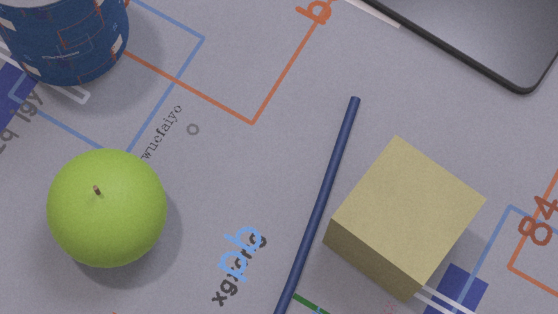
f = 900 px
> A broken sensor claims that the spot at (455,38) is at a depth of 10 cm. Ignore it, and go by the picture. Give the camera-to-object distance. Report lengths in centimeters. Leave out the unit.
55.1
